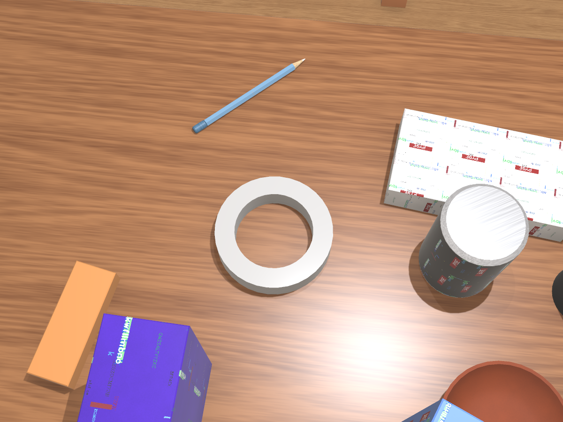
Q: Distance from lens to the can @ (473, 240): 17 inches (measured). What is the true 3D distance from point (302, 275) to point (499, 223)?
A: The direct distance between point (302, 275) and point (499, 223) works out to 5 inches.
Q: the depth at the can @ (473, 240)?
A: The can @ (473, 240) is at a depth of 17 inches.
